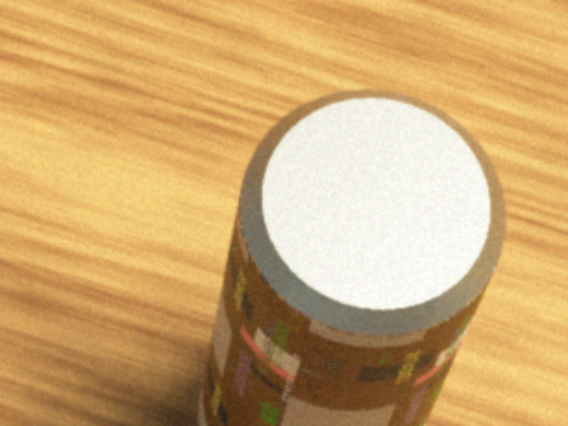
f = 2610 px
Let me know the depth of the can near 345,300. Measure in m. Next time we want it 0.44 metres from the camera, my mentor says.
0.502
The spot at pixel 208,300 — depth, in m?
0.644
